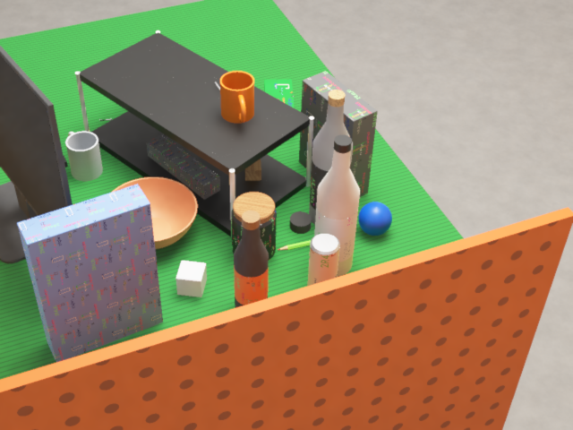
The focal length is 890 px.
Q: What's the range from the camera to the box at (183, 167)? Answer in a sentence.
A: The distance from the camera to the box at (183, 167) is 1.83 m.
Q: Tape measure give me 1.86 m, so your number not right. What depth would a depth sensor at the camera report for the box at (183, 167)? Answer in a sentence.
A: Measured from the camera, the box at (183, 167) is 1.86 m away.
